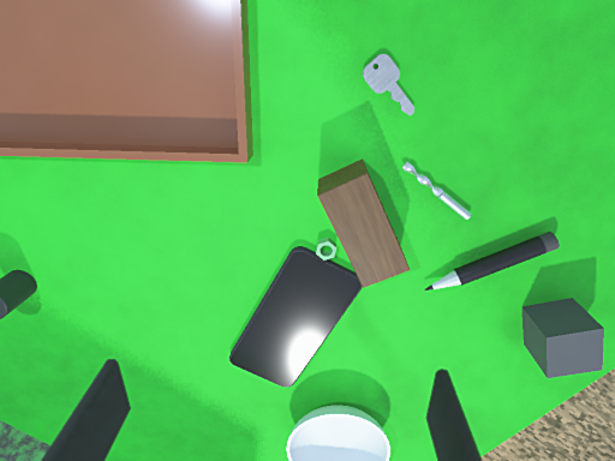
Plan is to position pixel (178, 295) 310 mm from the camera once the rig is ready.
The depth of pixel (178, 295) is 372 mm.
